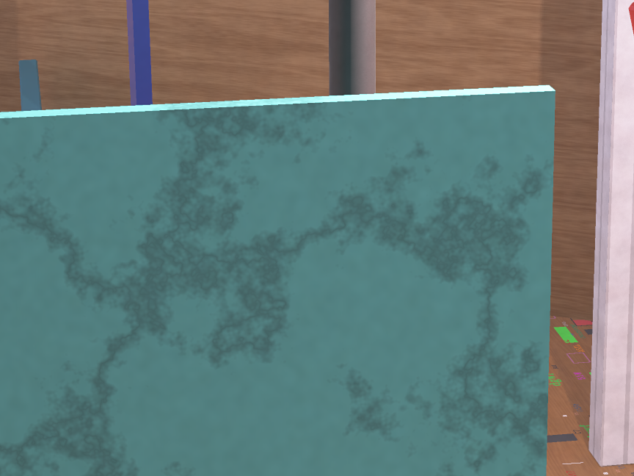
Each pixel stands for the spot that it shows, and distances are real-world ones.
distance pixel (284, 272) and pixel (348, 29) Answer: Around 1.1 ft.
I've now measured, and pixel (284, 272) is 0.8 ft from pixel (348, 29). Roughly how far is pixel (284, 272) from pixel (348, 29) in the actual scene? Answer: 0.8 ft.
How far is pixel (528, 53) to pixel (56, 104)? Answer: Around 3.3 ft.
